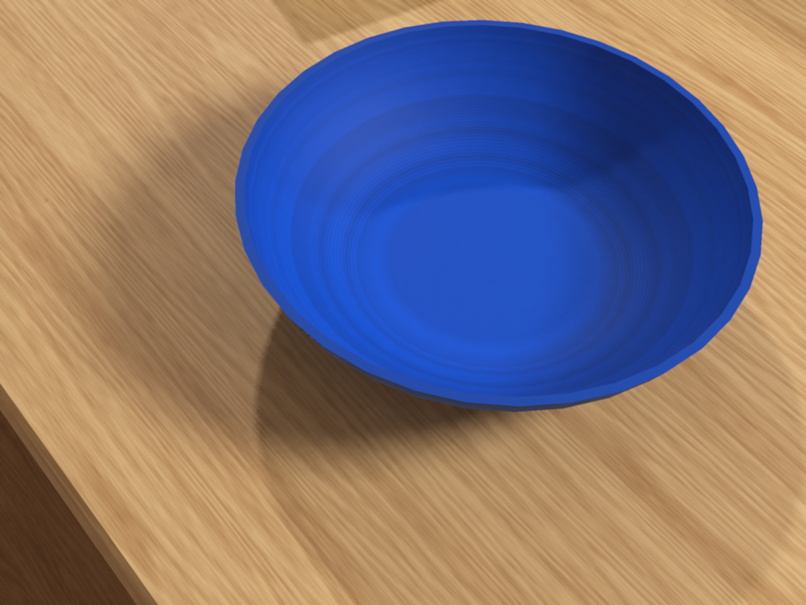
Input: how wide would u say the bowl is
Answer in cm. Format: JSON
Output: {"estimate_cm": 16.4}
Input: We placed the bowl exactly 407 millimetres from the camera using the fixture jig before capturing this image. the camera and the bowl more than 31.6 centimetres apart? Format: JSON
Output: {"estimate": true}
